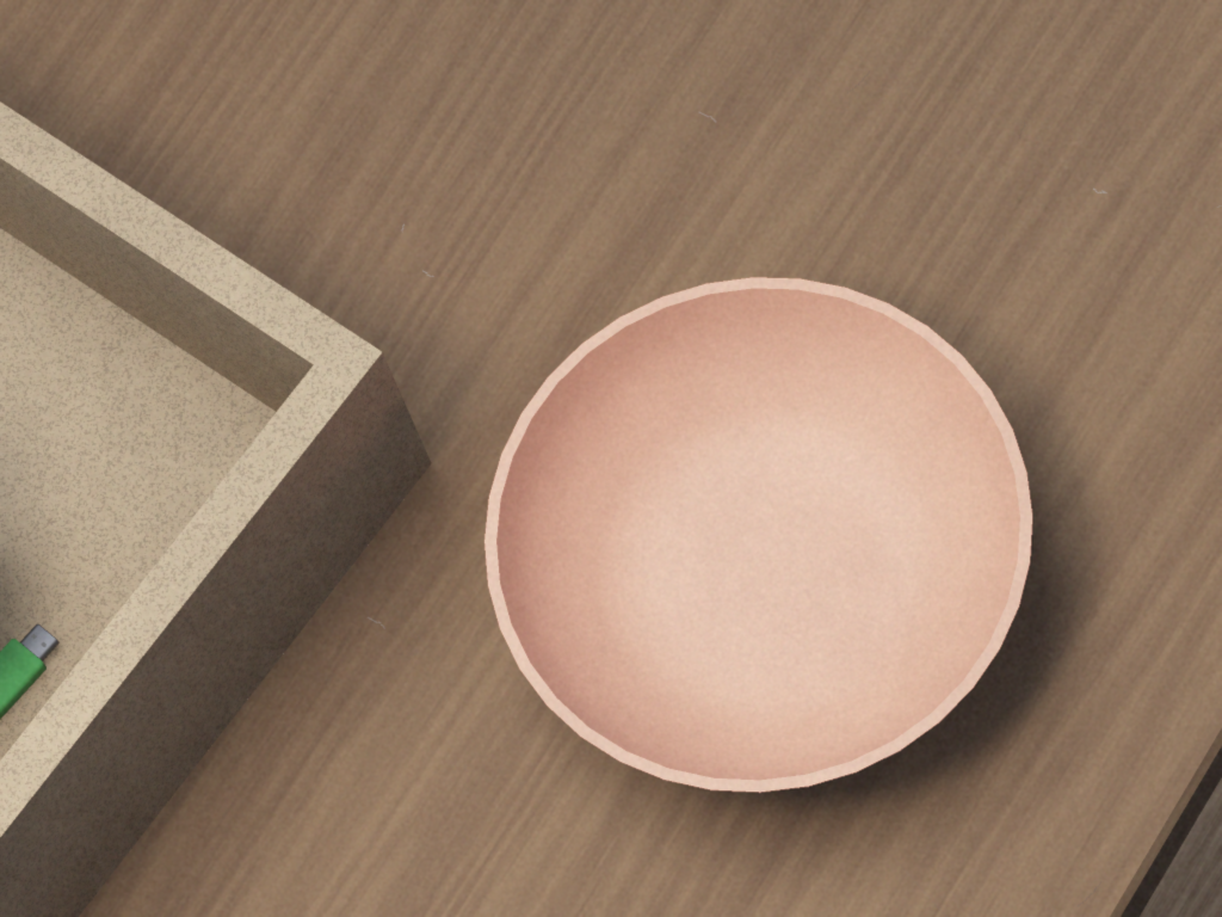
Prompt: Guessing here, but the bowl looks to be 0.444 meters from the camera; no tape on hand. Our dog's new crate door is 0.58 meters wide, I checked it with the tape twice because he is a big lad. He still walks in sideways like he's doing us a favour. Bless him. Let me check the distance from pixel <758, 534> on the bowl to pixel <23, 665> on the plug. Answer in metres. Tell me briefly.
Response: About 0.194 meters.

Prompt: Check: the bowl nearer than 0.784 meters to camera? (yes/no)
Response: No.

